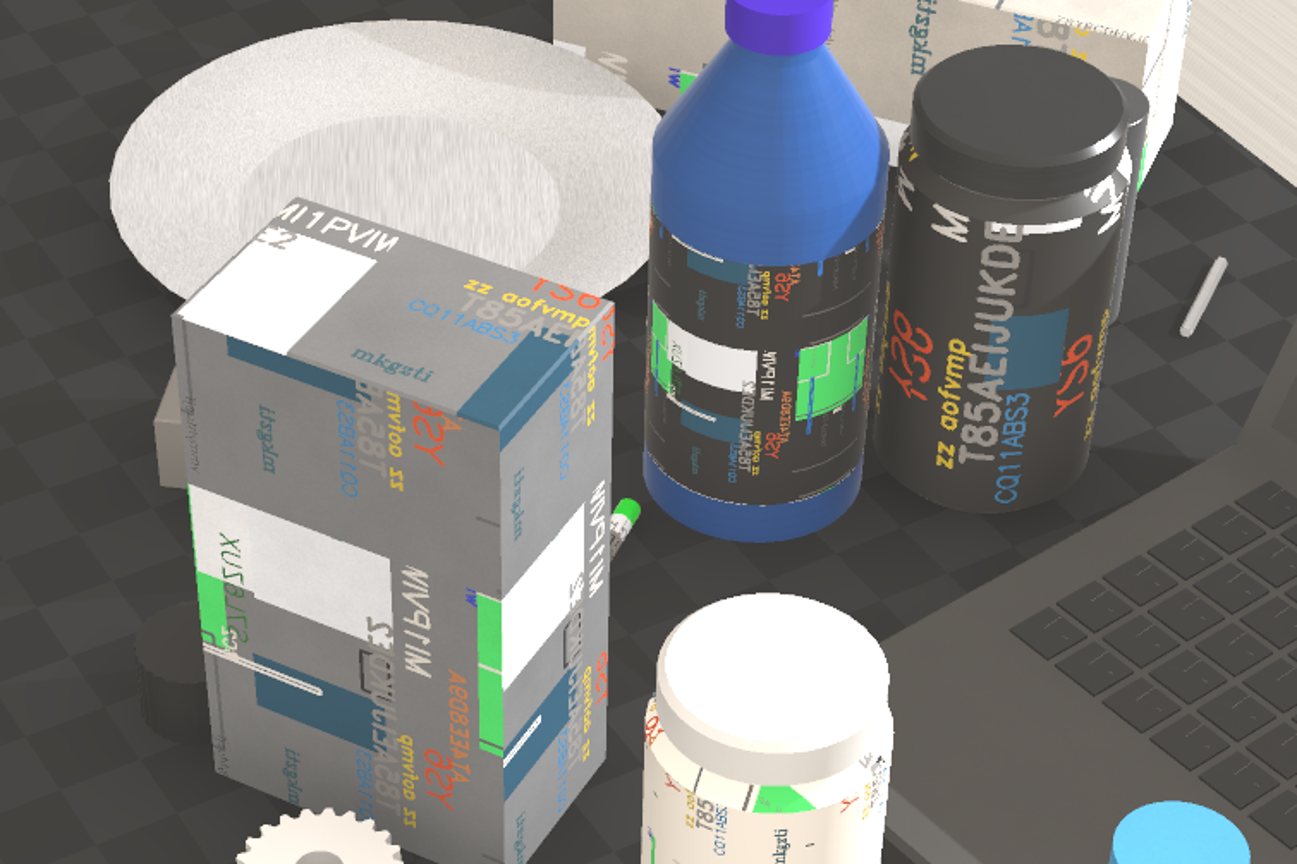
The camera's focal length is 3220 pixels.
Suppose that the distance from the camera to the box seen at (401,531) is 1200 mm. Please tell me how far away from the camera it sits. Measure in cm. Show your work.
Distance from the camera = 120.0 cm (from the question)
There's nothing to calculate: the depth is 120.0 cm.
